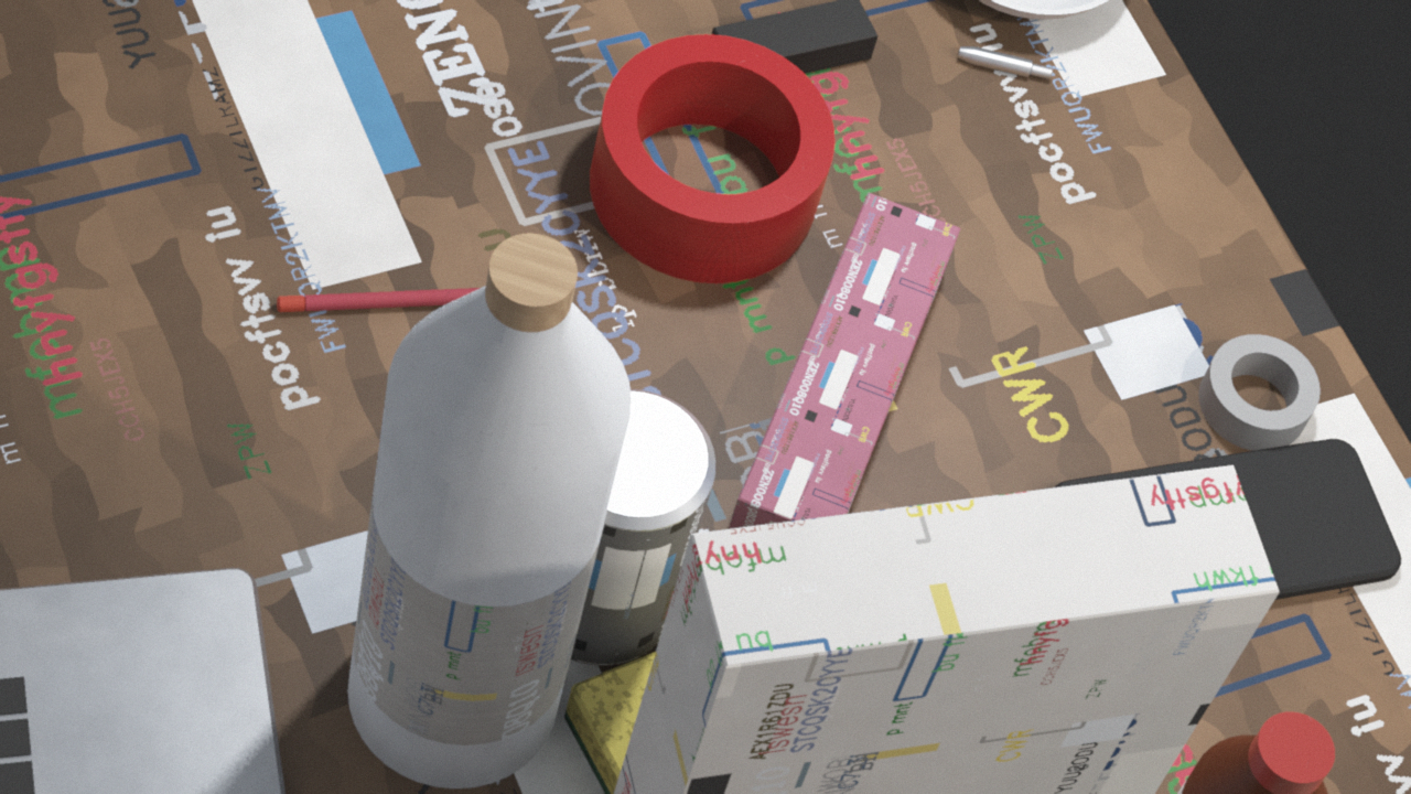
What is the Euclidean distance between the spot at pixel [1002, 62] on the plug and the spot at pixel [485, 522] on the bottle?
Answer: 20.6 inches
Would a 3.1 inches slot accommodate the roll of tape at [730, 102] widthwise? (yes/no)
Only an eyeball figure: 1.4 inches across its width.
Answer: no
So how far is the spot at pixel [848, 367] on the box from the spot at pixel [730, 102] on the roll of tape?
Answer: 6.4 inches
